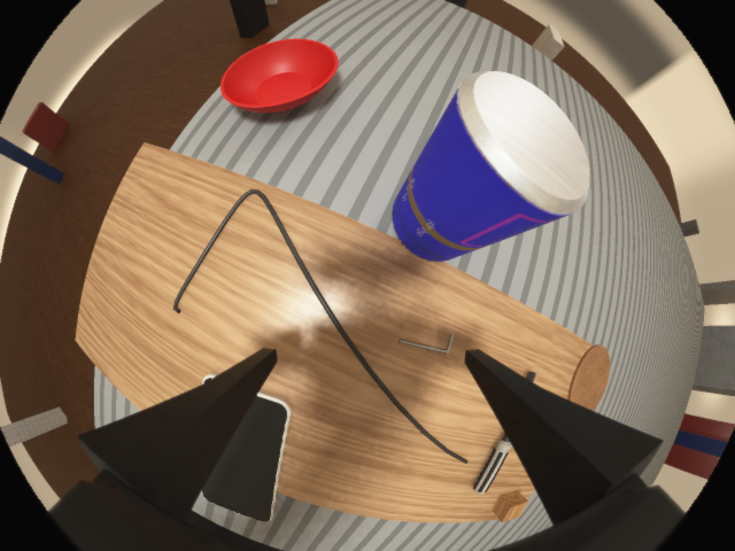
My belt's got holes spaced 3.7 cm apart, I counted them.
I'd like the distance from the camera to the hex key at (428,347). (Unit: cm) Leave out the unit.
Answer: 17.1
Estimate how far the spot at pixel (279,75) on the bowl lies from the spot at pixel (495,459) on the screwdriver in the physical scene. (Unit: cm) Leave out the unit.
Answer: 42.1
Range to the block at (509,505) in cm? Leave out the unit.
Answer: 14.6
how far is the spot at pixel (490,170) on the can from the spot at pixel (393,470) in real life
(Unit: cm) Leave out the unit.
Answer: 21.8
